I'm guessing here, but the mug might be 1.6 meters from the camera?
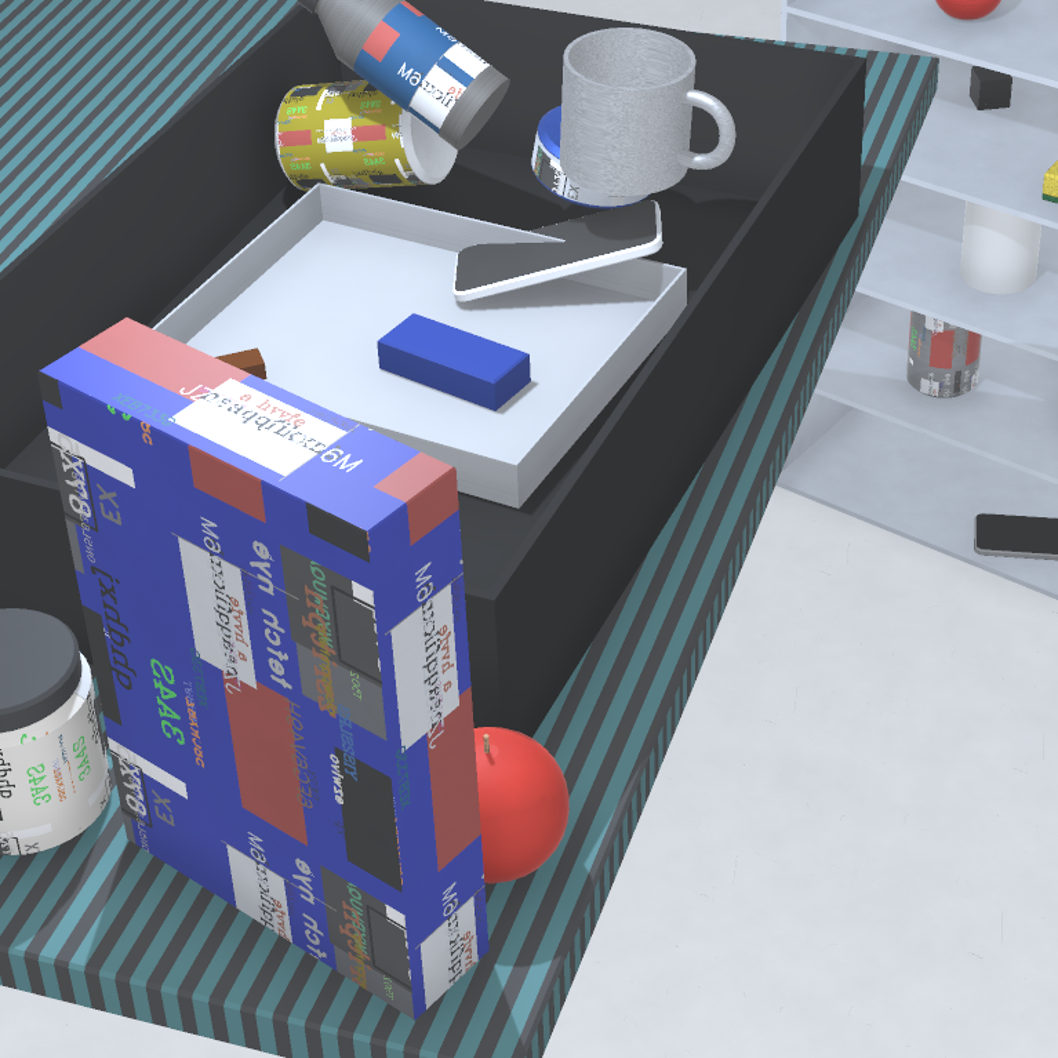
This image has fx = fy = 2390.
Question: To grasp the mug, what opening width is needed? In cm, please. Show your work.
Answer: Depth ≈ 149.7 cm
Endpoints: (562, 111), (727, 111)
Apparent size = 727 - 562 = 165 px
True size = depth × apparent size / focal length = 149.7 × 165 / 2390 = 10.3 cm
